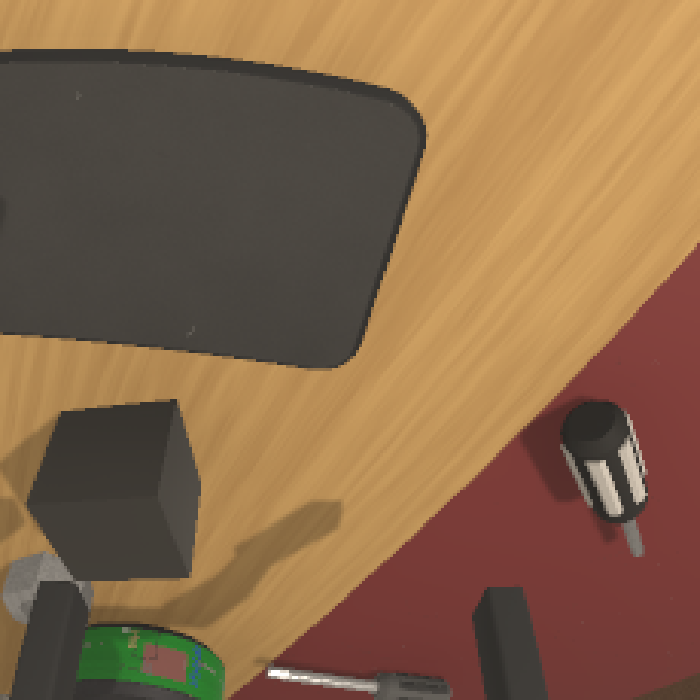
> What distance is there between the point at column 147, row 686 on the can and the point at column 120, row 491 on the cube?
12.6 centimetres.
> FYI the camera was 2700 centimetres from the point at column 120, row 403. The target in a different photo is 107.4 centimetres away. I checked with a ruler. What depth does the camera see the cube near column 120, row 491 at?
12.5 centimetres.
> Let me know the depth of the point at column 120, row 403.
It looks closer to 15.1 centimetres, so I'd double-check that 2700 centimetres.
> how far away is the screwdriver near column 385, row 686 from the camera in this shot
25.1 centimetres.
